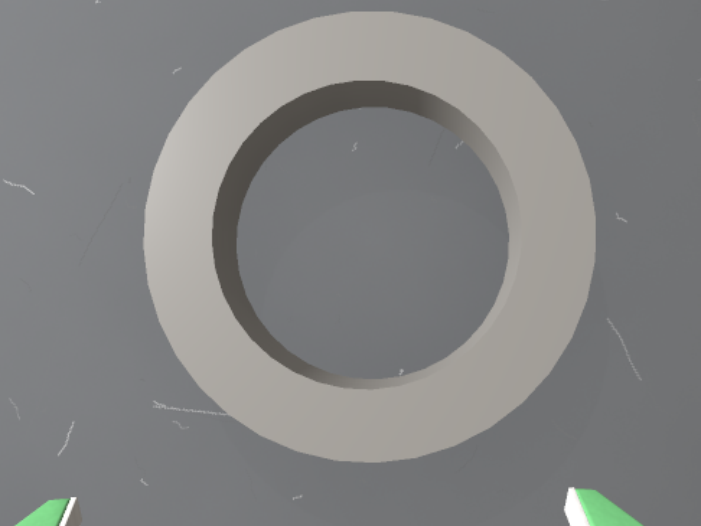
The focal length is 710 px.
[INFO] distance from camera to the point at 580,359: 19 centimetres
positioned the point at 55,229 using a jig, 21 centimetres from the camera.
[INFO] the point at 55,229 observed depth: 21 centimetres
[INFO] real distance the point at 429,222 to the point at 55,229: 11 centimetres
